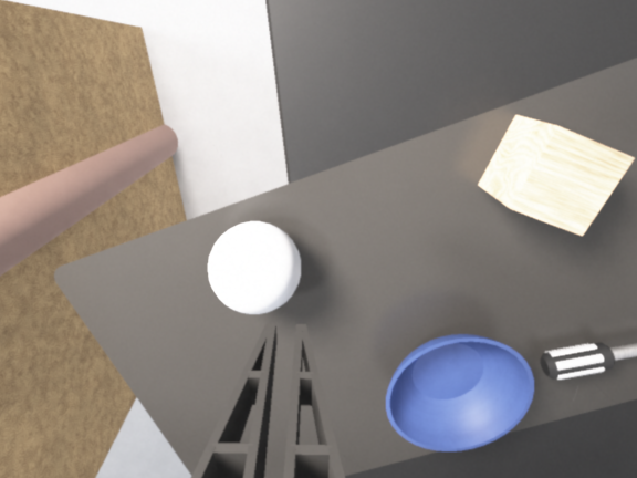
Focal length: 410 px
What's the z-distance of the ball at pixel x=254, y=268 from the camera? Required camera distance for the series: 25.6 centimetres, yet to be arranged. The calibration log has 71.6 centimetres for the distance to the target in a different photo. 22.9 centimetres
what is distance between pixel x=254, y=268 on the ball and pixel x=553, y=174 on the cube 16.7 centimetres
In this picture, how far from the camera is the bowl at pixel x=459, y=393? 33.3 centimetres
